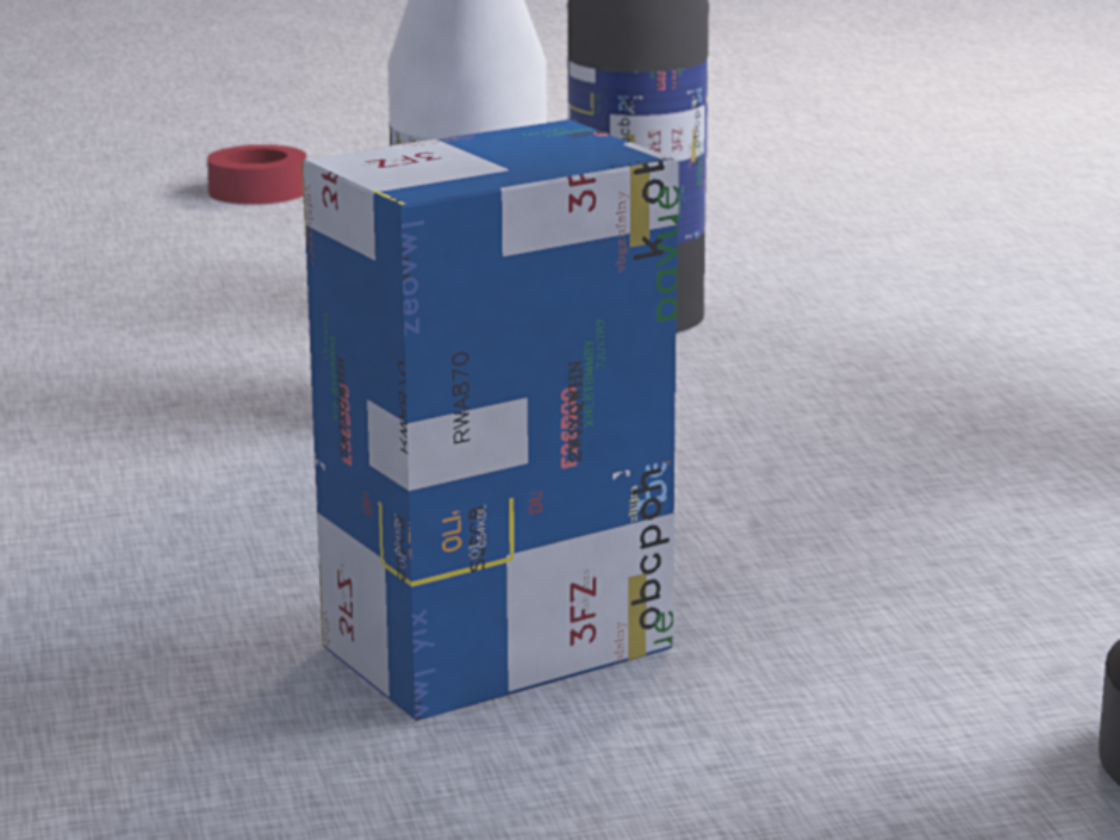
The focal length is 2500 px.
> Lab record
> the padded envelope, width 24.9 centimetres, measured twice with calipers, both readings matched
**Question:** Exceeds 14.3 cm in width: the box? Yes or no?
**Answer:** No.

